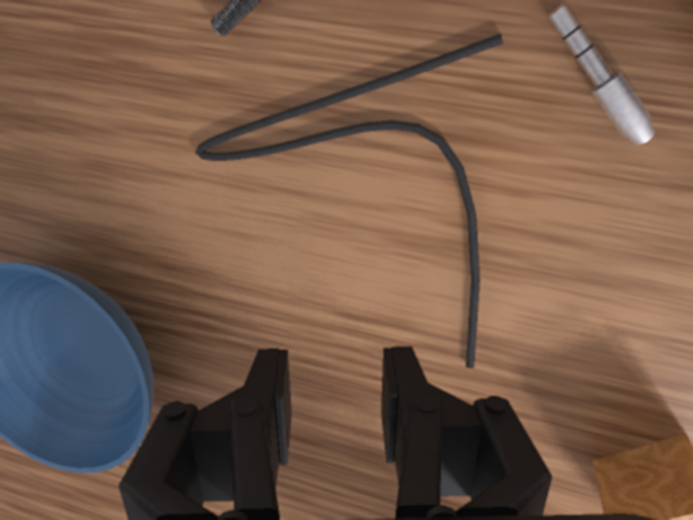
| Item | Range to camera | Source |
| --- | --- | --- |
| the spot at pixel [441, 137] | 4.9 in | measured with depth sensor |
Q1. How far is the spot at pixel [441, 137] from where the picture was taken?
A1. From what you told me, 4.9 in.

